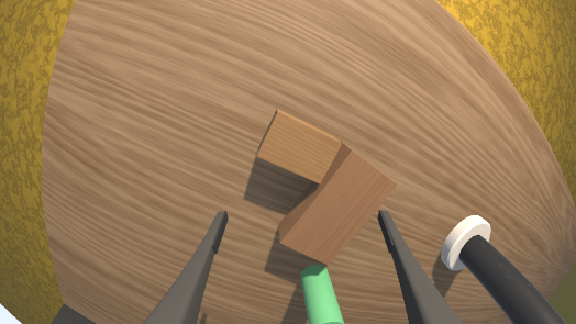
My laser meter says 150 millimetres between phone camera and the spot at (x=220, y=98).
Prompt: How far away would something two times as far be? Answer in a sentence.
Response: Going by the figure you gave, it's 300 millimetres.

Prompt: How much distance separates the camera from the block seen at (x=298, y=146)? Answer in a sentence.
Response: In camera coordinates, the block seen at (x=298, y=146) has a depth of 143 millimetres.

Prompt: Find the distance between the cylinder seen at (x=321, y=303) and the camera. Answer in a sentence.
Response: The cylinder seen at (x=321, y=303) is at a depth of 156 millimetres.

